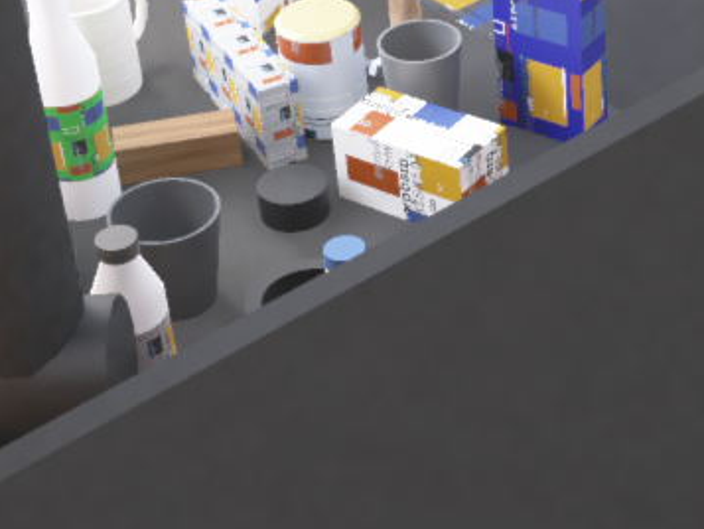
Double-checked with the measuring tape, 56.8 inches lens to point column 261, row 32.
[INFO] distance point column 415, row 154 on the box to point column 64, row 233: 13.2 inches
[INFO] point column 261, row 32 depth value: 56.8 inches
